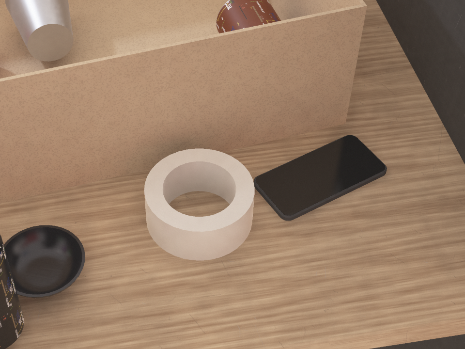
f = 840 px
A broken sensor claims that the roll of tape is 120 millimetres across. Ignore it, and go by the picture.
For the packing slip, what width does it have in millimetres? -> 110 millimetres
